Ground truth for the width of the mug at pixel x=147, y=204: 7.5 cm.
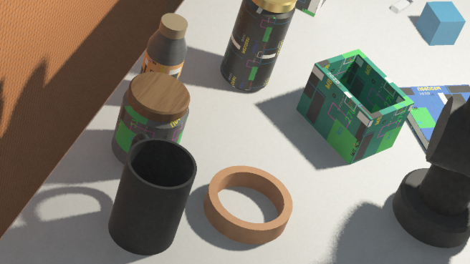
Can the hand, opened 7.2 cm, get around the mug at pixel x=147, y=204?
no
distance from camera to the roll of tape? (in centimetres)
131.9 cm from the camera.
